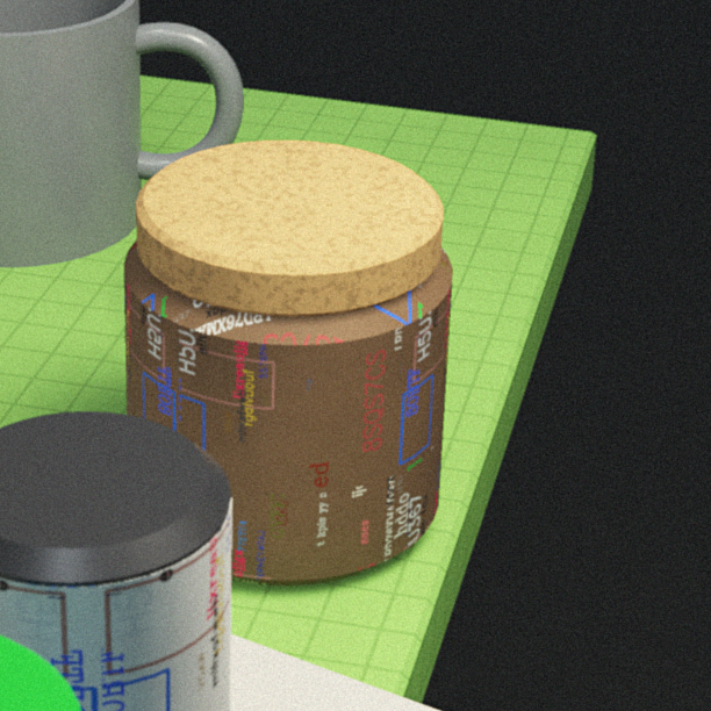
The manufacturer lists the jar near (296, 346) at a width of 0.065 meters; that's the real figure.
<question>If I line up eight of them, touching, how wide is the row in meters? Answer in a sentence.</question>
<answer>Going by the figure you gave, it's 0.52 meters.</answer>
